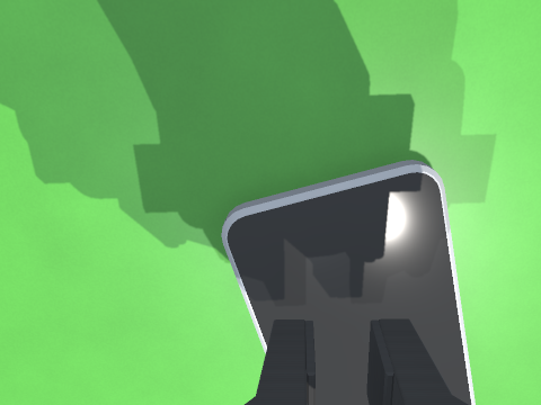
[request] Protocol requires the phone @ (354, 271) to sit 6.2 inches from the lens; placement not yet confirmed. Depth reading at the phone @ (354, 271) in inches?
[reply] 5
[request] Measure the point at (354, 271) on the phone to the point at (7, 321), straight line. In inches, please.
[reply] 4.9
